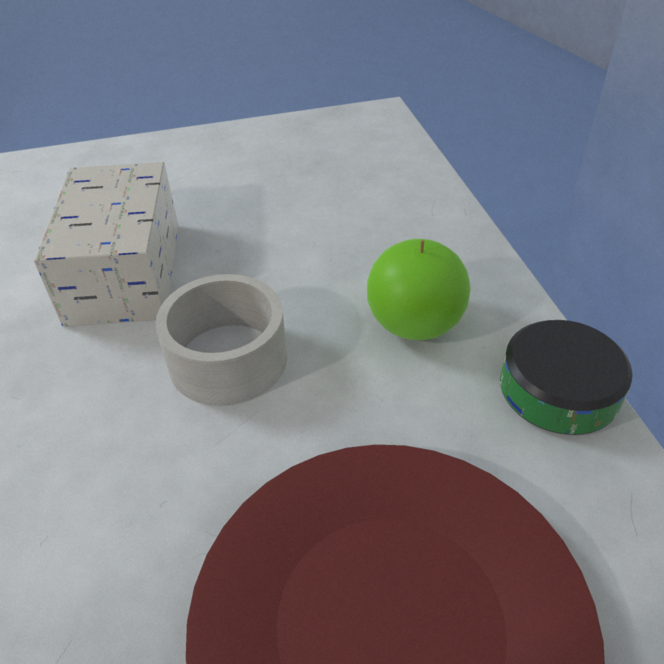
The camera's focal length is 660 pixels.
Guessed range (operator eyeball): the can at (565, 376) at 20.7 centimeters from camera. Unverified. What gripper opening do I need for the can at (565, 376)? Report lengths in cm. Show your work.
Depth ≈ 44.9 cm
Edge pixels: (505, 357), (625, 397)
Size in the image = √((625 − 505)² + (397 − 357)²) = 126 px
Actual size = depth × size in the image ÷ focal length = 44.9 × 126 ÷ 660 = 8.6 cm
